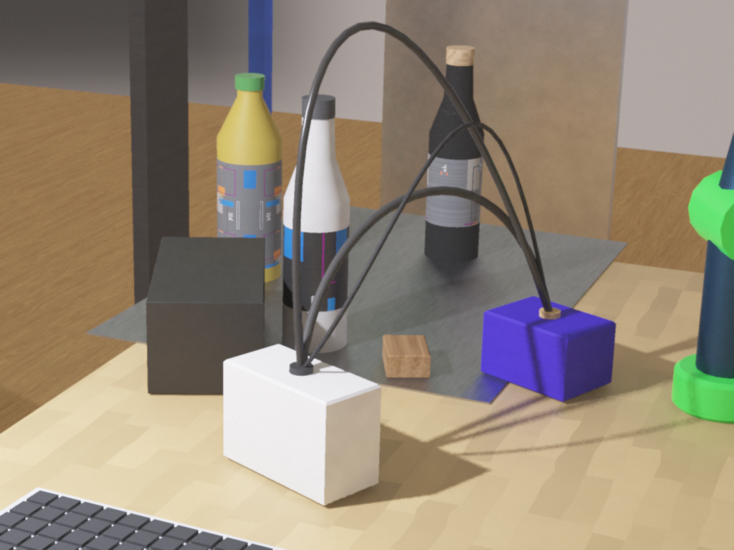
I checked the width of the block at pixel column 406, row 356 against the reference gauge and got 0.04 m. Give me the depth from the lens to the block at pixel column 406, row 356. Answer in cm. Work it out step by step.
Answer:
Actual span = 4.0 cm, as given
Edges: (383, 356), (430, 356)
Apparent span = 430 - 383 = 47 px
Focal length: about 1540 px
Depth = focal length * actual span / apparent span = 1540 * 4.0 / 47 = 131.1 cm
